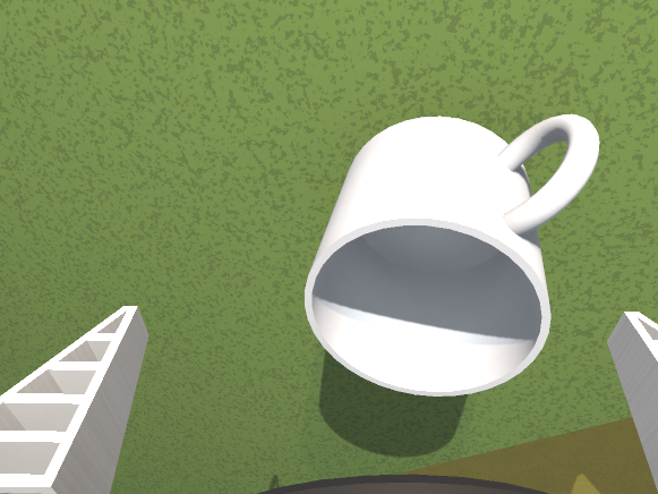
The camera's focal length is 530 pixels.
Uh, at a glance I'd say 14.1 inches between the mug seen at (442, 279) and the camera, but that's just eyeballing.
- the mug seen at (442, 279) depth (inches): 11.1
